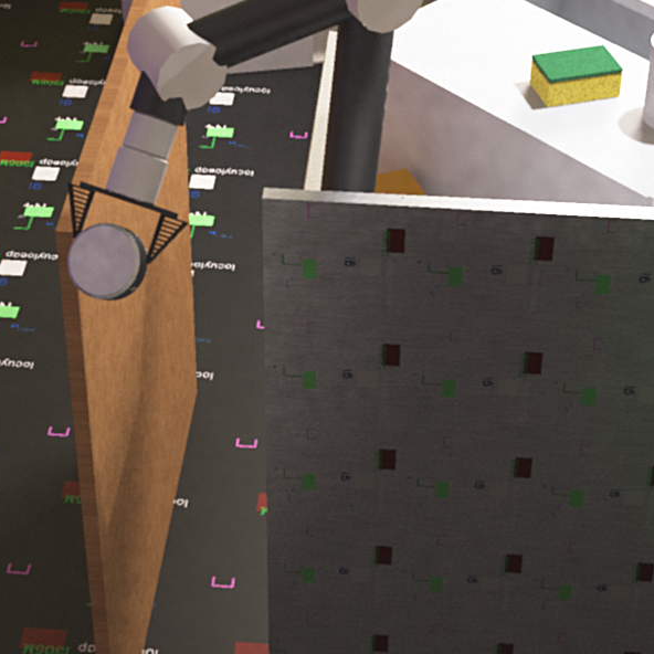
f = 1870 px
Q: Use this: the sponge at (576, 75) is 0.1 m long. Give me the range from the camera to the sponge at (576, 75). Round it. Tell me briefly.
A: 2 m from the camera.
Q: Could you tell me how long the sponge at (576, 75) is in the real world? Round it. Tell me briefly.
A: According to the information above, 0.1 m.
